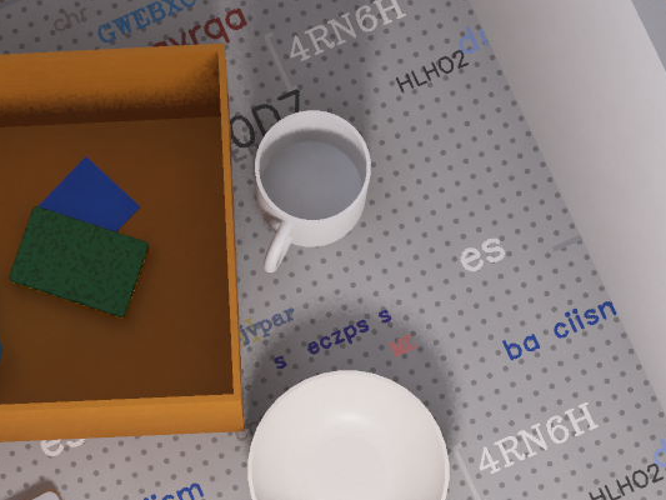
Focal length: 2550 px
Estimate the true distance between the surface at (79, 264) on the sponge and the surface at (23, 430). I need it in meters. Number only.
0.15
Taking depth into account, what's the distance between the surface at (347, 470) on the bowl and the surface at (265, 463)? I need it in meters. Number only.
0.07
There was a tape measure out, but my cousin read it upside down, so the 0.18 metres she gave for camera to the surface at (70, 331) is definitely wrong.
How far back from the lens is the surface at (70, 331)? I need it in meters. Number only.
2.02
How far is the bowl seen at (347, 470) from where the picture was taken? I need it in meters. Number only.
2.01
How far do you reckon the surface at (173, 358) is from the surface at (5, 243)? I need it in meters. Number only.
0.16
